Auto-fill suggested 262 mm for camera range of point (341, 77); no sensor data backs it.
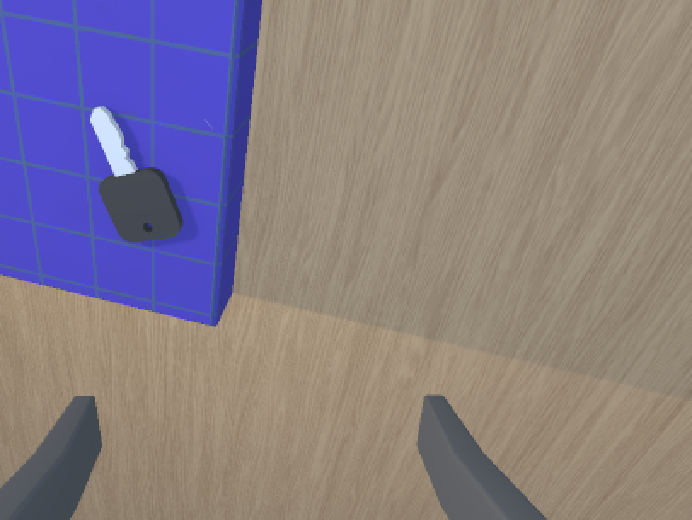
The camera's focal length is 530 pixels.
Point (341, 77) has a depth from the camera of 763 mm.
